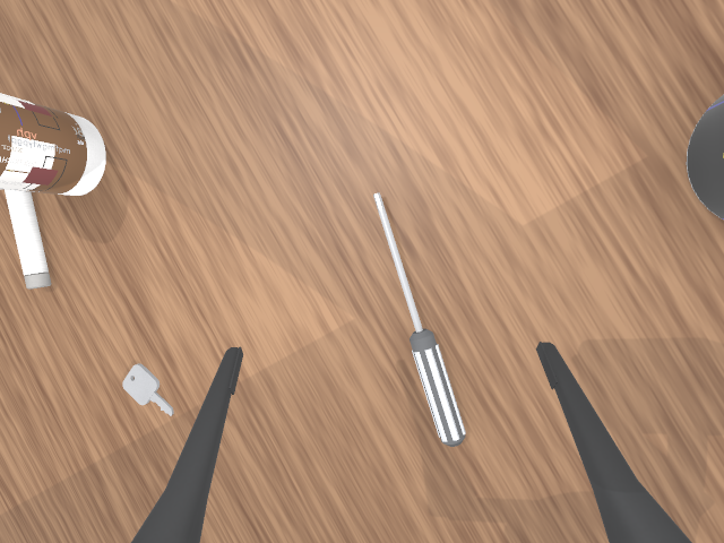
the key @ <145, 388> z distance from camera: 0.299 m
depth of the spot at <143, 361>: 0.301 m
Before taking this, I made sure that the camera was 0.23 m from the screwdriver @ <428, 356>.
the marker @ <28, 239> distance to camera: 0.299 m
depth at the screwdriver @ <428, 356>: 0.23 m
